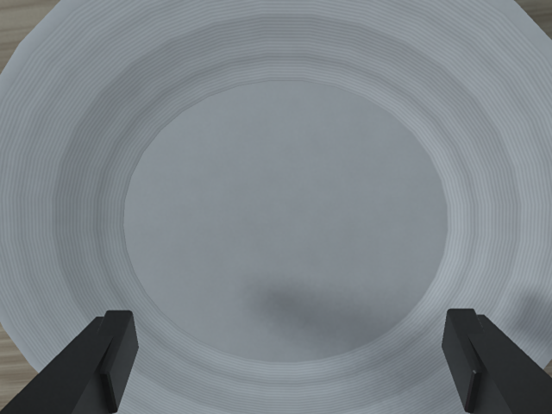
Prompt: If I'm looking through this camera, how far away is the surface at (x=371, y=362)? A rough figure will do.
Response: The surface at (x=371, y=362) sits about 19 cm away.

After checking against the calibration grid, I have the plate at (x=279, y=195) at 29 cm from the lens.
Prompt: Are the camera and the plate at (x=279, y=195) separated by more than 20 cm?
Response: yep

